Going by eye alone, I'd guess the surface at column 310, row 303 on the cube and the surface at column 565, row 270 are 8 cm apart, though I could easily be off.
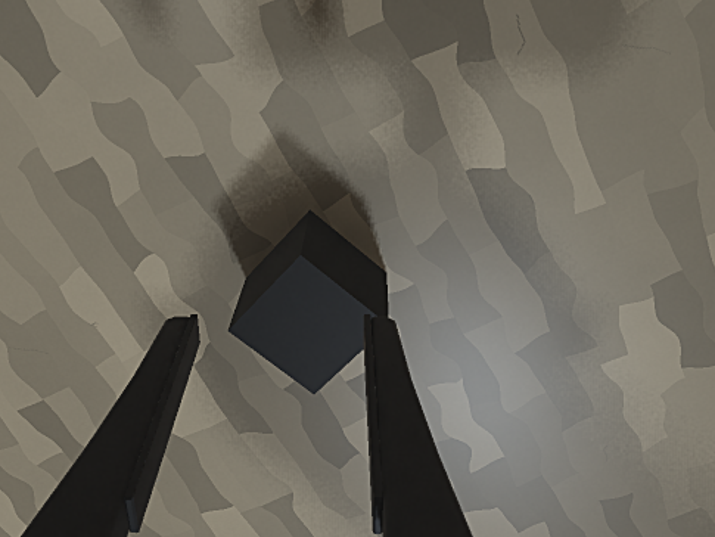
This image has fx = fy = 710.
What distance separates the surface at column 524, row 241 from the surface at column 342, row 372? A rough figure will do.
6 cm

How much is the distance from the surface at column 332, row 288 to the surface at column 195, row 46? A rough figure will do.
6 cm

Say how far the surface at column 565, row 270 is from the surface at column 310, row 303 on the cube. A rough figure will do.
6 cm

